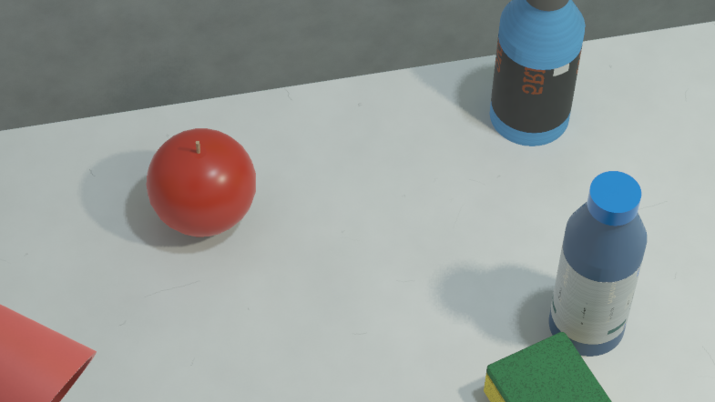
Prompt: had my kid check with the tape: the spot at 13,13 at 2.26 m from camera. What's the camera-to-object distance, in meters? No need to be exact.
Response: 2.26 m

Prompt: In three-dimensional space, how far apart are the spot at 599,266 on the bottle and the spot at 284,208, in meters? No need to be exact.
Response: 0.34 m

